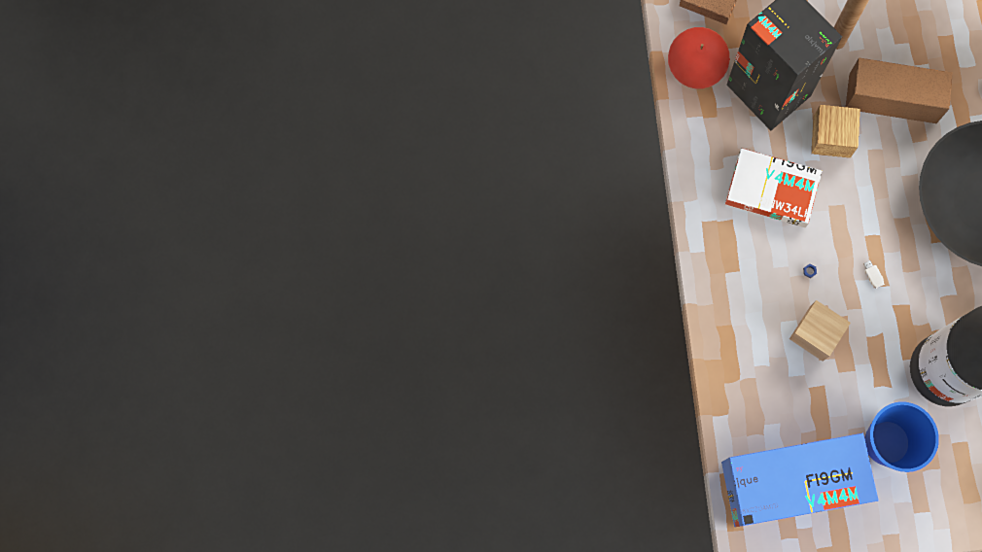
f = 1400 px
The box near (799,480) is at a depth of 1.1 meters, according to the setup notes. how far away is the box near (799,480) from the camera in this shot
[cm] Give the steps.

Distance ≈ 110.0 cm (from the question)
So the depth is 110.0 cm.
